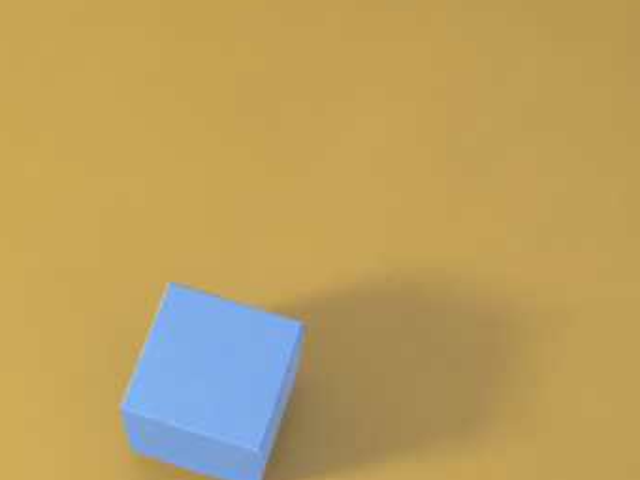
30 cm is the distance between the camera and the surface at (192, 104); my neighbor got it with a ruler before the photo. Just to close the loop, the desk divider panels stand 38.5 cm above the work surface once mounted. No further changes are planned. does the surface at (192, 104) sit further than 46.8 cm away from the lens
no
